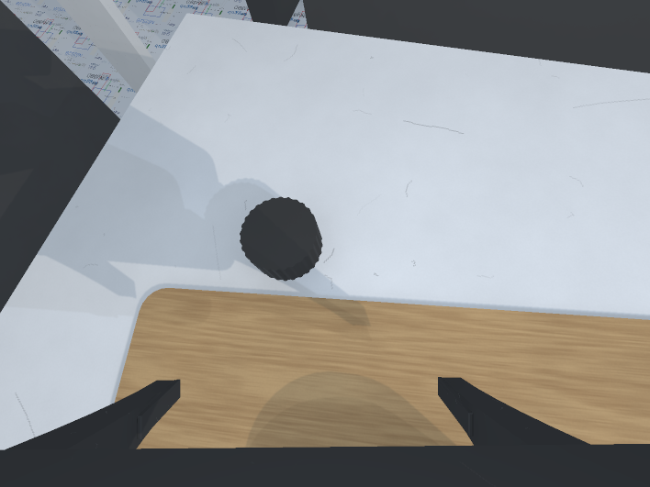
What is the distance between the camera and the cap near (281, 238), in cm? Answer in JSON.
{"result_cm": 16.3}
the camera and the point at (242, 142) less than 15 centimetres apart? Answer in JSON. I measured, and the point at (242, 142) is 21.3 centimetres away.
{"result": false}
